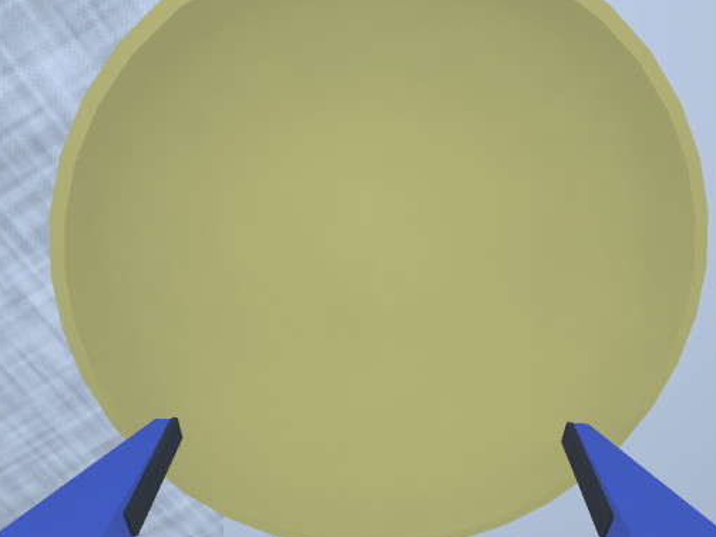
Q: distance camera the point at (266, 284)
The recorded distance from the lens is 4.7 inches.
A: 4.7 inches
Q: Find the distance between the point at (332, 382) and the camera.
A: 4.9 inches
